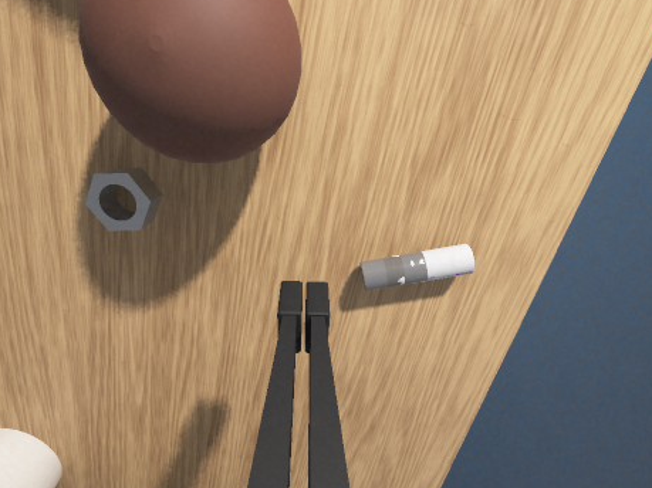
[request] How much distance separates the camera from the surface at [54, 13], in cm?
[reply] 13.9 cm.
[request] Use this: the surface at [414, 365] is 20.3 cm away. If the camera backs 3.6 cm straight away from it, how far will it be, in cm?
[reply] 23.9 cm.
